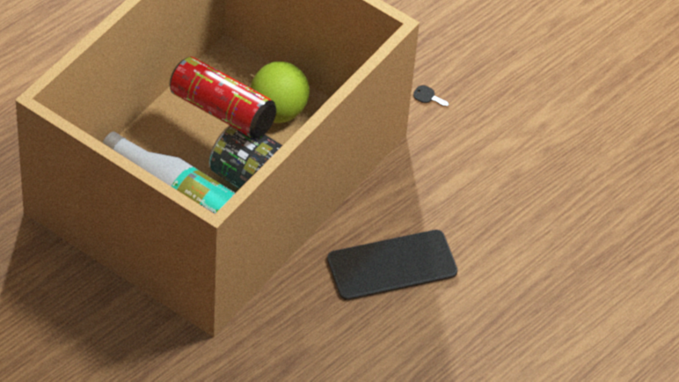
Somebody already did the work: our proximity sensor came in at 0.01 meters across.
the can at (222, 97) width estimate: 0.05 meters
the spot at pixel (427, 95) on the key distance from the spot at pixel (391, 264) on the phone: 0.28 meters
